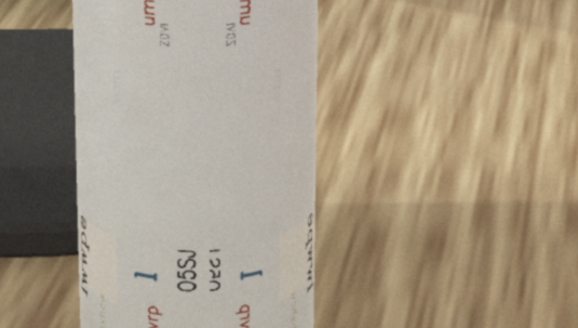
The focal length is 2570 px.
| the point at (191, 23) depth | 53.5 cm |
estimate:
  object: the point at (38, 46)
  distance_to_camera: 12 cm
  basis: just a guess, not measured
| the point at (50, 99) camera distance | 78.7 cm |
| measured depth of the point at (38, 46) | 83.4 cm |
